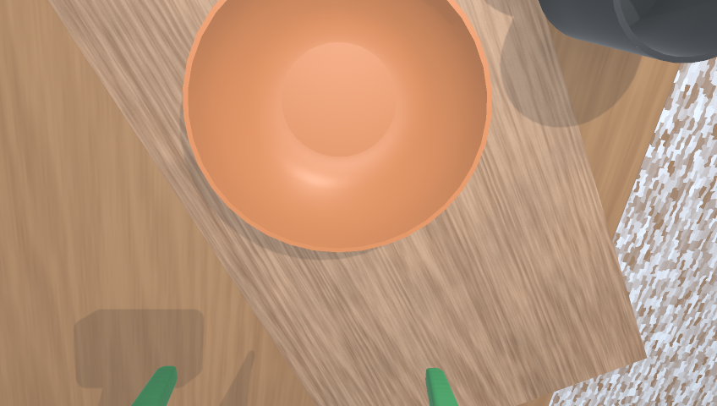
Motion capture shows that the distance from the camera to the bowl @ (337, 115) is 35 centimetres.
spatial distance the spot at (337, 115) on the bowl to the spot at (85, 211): 19.6 centimetres.
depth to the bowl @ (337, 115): 35 centimetres.
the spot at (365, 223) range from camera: 35.4 centimetres.
